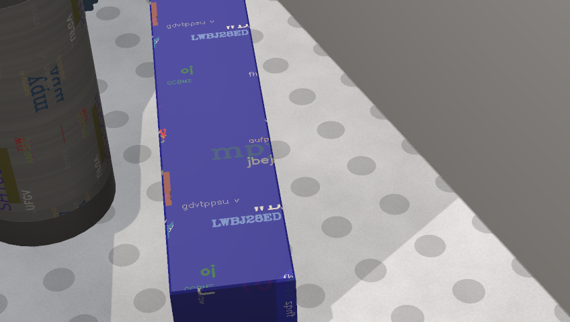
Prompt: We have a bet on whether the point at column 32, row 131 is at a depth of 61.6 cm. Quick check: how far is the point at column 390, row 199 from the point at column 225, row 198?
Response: 8.9 cm

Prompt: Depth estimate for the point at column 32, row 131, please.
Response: 45.5 cm

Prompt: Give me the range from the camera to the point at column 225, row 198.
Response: 45.6 cm

